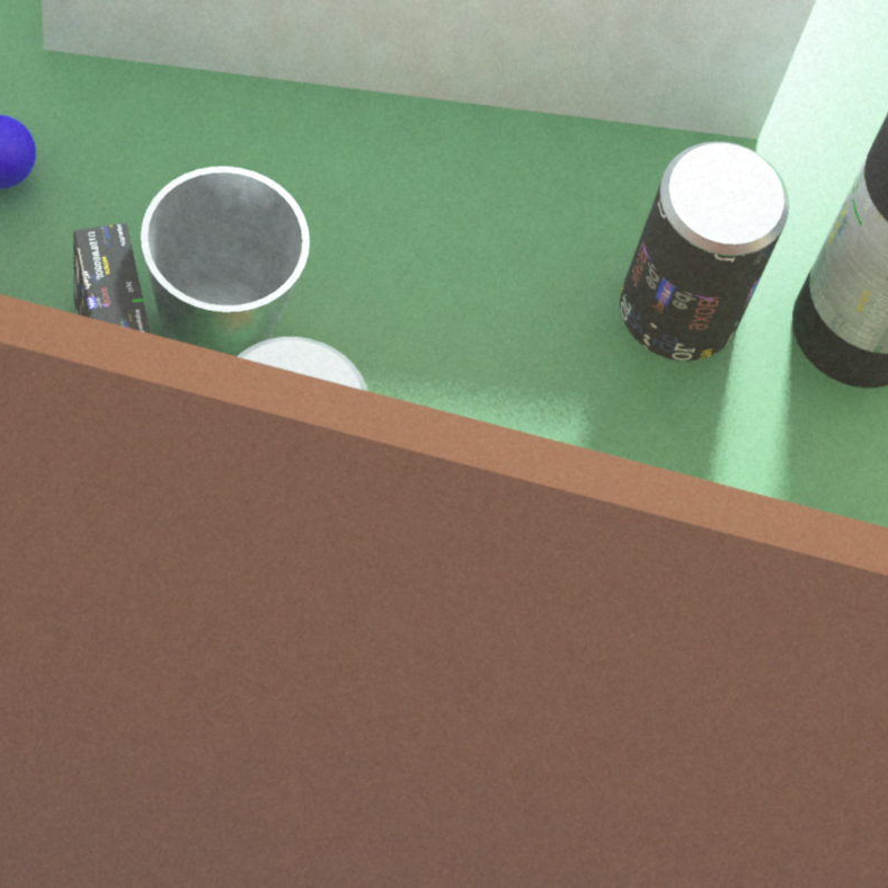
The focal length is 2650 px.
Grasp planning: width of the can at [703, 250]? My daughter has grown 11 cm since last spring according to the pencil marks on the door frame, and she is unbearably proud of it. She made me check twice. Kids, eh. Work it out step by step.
Distance ≈ 134.3 cm
Opposite edges: (644, 229), (762, 274)
Size in the image = √((762 − 644)² + (274 − 229)²) = 126 px
Real size = distance × size in the image / focal length = 134.3 × 126 / 2650 = 6.4 cm
